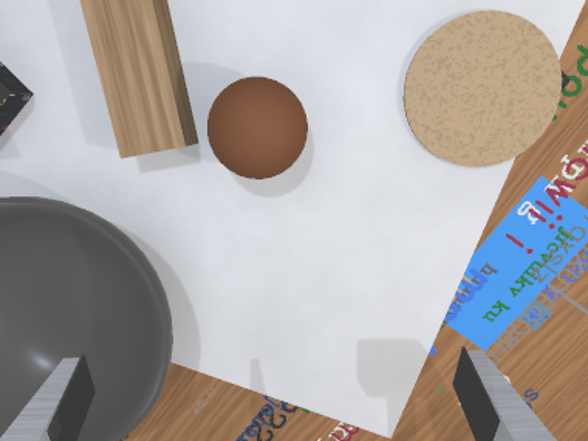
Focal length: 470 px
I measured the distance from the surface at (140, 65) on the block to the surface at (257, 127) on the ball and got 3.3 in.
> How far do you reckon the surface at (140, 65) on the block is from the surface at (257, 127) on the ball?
3.3 in
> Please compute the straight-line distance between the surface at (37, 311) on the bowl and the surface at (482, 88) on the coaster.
about 12.9 in
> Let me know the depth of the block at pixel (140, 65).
about 10.4 in
